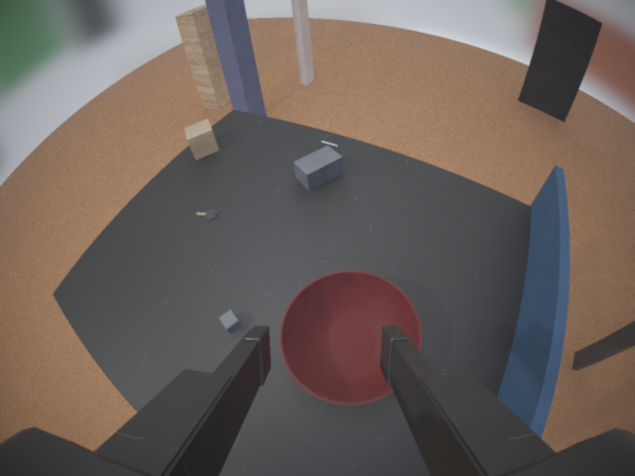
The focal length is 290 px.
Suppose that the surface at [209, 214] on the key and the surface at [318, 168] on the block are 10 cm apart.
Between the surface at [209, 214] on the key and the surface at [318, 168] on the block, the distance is 10 cm.
